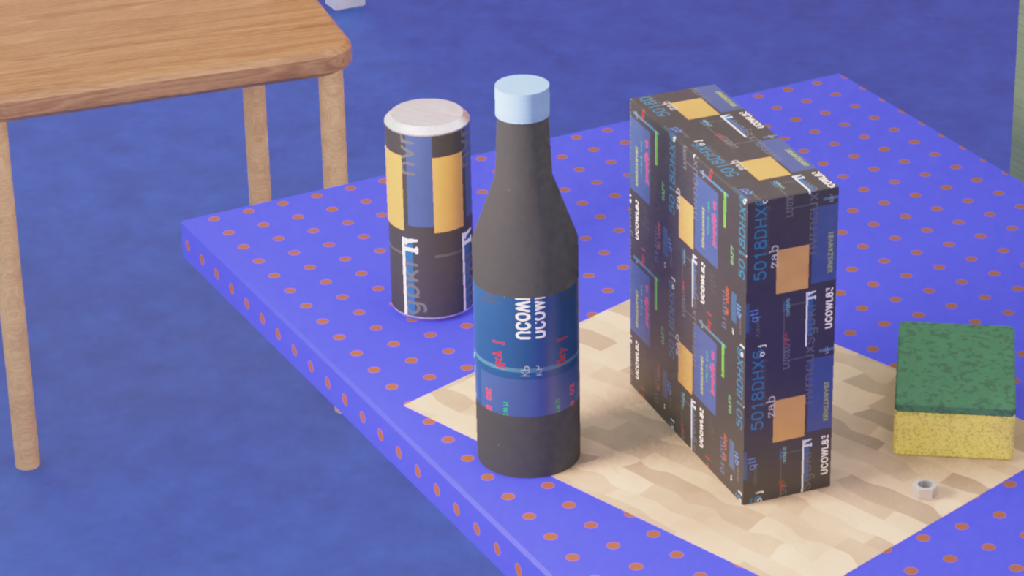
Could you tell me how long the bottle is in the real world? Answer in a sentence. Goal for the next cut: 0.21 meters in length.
Along its longest axis, the bottle measures 0.24 meters.

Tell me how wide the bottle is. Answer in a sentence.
The true width of the bottle is 0.06 meters.

